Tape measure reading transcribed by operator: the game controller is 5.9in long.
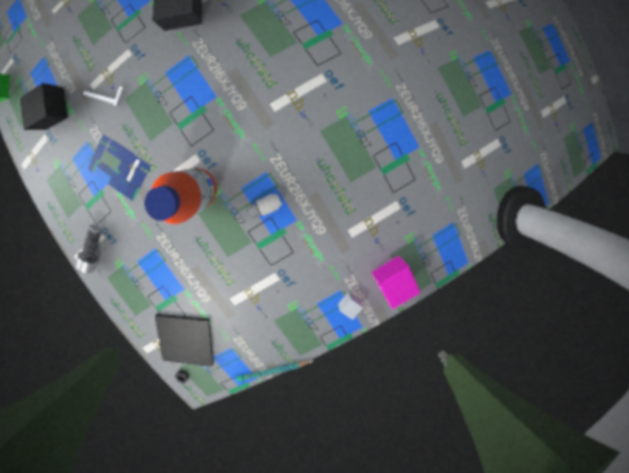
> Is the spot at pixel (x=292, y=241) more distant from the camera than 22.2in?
no
